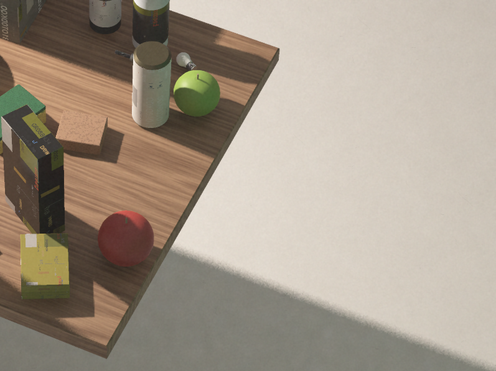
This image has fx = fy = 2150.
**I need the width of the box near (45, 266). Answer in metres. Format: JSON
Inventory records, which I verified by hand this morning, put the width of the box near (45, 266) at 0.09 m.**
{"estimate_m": 0.09}

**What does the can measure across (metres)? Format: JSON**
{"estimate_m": 0.07}

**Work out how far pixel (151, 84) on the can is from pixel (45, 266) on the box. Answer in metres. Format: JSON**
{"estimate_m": 0.43}

